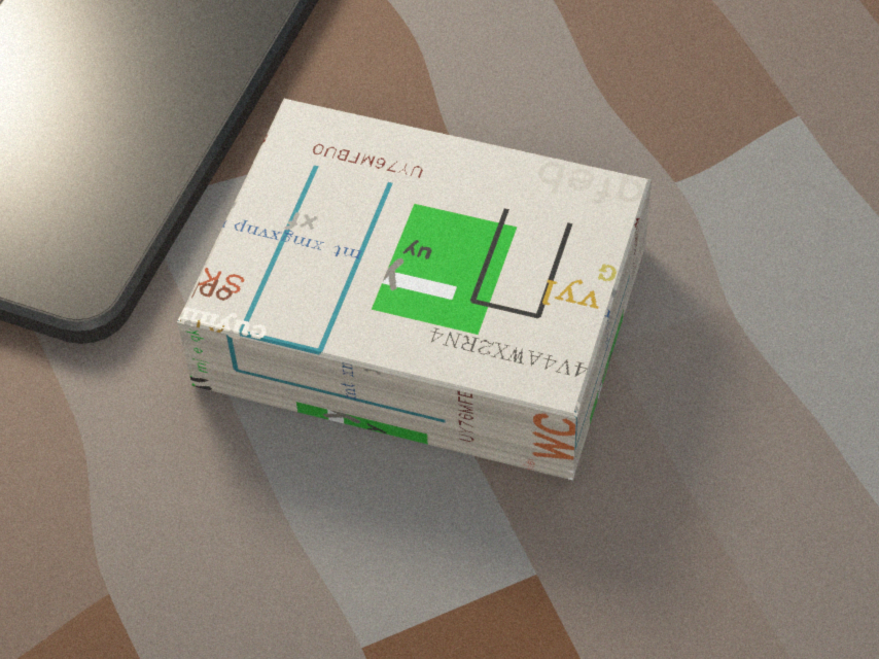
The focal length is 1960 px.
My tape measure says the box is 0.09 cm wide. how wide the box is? That 0.09 cm doesn't fit this picture. I'd estimate 0.09 m.
